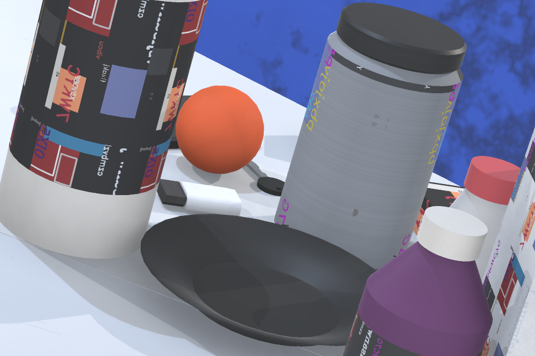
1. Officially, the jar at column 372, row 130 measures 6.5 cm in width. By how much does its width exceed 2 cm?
4.5 cm
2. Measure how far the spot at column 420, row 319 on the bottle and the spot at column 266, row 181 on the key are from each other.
29.9 cm
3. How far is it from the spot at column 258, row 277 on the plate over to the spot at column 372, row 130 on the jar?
8.6 cm
